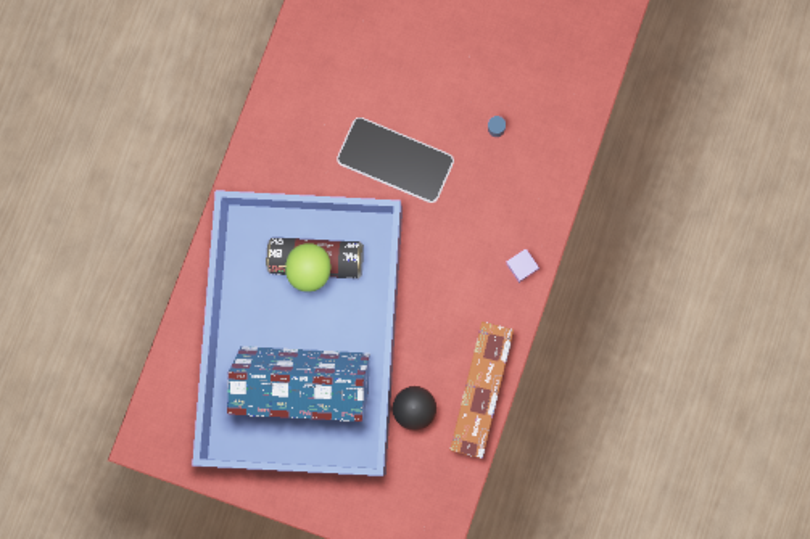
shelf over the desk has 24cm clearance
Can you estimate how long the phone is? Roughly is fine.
16cm.
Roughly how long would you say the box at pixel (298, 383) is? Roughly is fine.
19cm.
